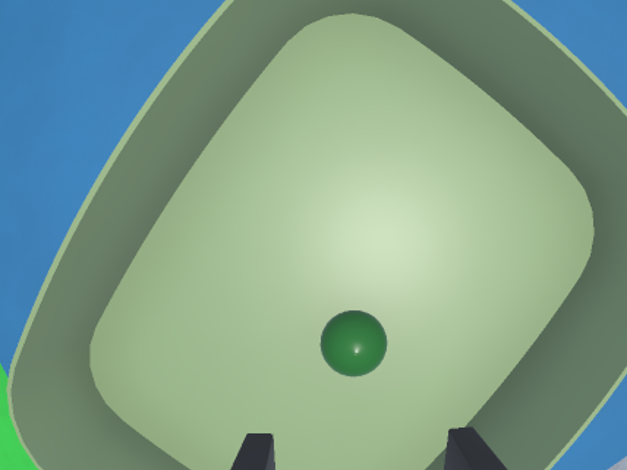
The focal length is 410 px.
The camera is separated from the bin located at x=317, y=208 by 21.3 cm.
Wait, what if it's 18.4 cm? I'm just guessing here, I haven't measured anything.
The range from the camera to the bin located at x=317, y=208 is 21.3 cm.
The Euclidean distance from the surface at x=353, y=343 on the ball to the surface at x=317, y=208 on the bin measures 7.2 cm.
